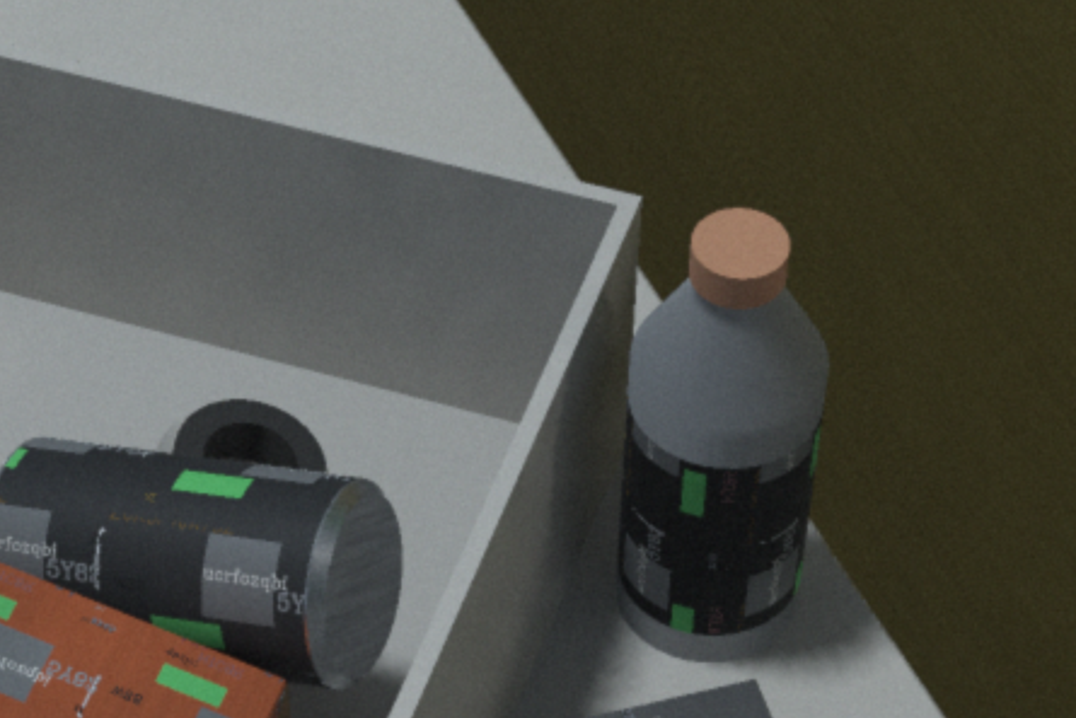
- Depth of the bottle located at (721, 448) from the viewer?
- 1021 mm.
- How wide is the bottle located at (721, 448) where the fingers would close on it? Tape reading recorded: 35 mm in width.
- 35 mm.
